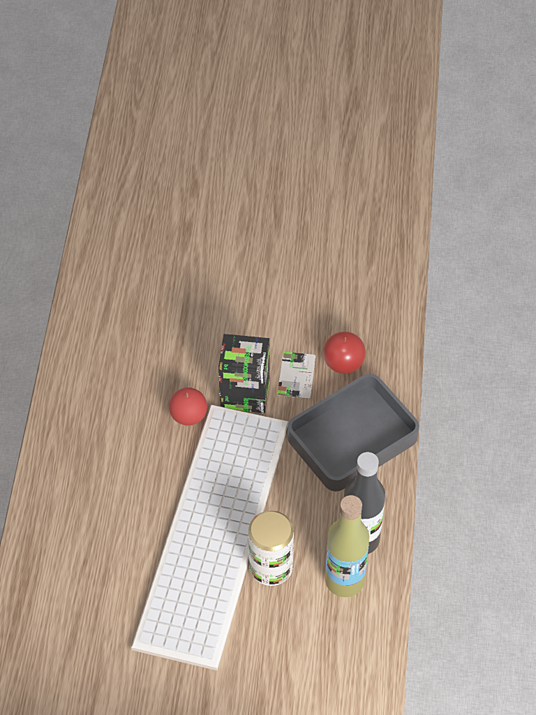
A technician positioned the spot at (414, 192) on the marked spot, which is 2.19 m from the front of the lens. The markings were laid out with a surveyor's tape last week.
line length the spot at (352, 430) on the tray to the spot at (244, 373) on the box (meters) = 0.16
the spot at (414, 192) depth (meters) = 2.19
